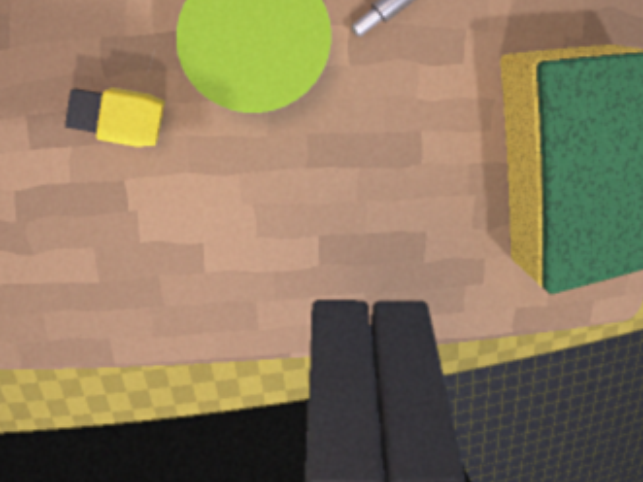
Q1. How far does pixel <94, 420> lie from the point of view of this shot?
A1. It's 238 mm away.

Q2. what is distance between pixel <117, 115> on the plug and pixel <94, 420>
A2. Looks like 137 mm.

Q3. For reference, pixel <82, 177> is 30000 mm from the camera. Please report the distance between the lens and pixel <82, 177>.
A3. It looks closer to 199 mm, so I'd double-check that 30000 mm.

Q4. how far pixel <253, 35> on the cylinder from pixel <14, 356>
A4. Roughly 163 mm in a straight line.

